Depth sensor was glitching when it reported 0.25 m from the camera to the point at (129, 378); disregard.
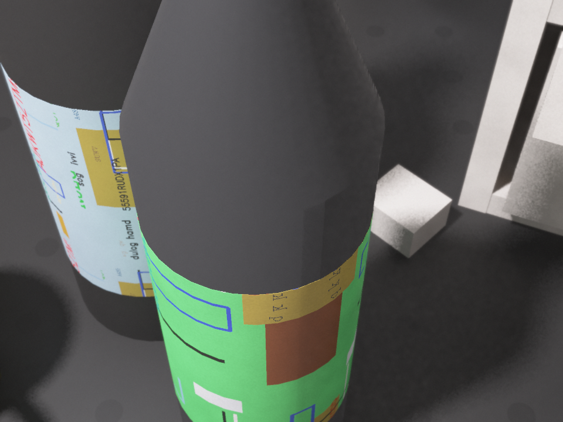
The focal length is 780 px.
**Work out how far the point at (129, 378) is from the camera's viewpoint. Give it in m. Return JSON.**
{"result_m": 0.377}

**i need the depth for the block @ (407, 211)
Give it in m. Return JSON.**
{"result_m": 0.416}

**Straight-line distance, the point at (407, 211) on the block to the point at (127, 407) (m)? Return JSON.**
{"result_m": 0.174}

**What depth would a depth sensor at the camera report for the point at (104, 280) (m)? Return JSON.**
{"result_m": 0.355}

